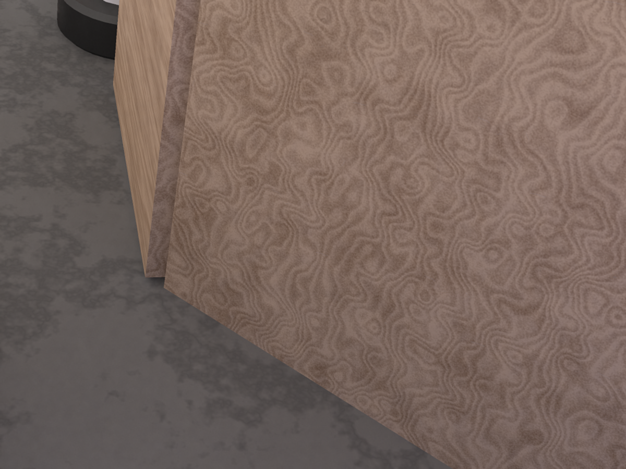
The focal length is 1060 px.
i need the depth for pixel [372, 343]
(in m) About 0.516 meters
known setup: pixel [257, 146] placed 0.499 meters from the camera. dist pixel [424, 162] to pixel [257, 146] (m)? About 0.09 meters
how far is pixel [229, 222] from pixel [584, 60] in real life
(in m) About 0.212 meters
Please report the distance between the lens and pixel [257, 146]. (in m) 0.499 meters
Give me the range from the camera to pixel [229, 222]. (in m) About 0.534 meters
